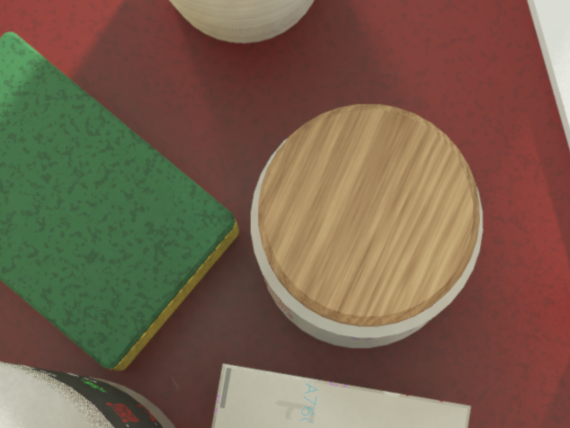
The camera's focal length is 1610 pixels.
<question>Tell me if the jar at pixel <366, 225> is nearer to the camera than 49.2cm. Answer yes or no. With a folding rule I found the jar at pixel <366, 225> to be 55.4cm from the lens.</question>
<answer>No.</answer>
